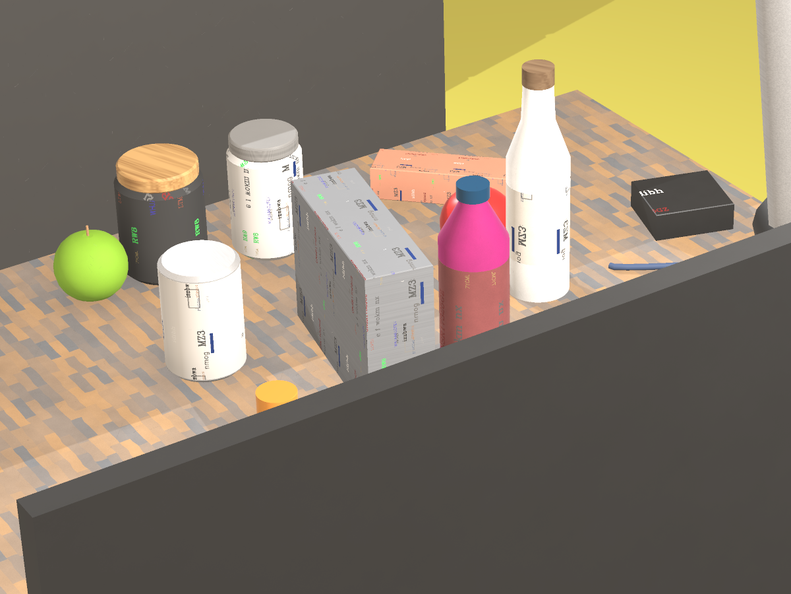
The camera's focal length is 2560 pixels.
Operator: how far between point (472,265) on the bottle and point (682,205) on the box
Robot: Roughly 34 centimeters.
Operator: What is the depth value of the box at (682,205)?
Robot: Roughly 251 centimeters.
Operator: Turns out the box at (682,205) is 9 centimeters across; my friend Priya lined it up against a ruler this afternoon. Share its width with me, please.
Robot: 9 centimeters.
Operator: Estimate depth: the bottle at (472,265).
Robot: Roughly 217 centimeters.
